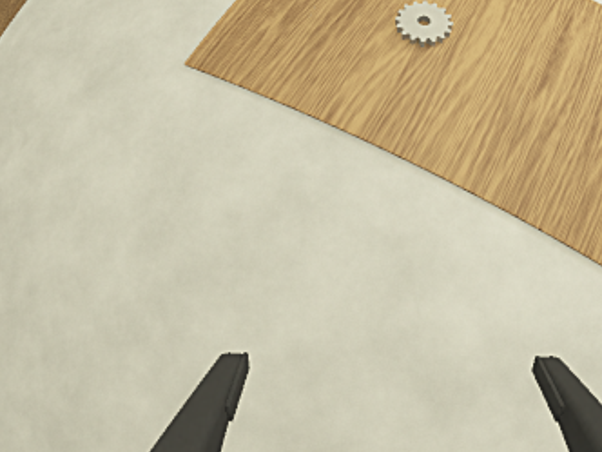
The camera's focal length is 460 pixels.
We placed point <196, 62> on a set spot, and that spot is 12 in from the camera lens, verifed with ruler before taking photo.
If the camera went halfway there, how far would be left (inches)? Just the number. 6
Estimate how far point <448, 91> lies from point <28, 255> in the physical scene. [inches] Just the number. 12
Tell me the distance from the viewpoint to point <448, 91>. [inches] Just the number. 10.5
